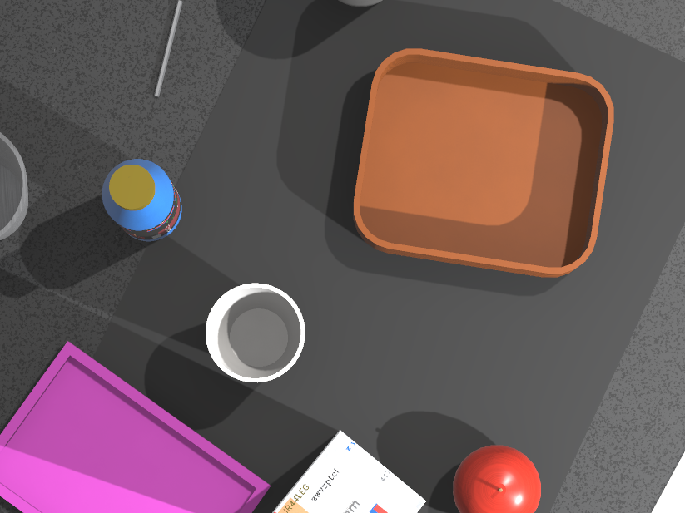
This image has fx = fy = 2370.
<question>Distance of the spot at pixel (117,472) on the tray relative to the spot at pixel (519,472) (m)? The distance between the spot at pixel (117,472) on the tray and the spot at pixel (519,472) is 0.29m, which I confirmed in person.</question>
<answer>0.29m.</answer>
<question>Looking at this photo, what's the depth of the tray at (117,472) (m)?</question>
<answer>1.71m.</answer>
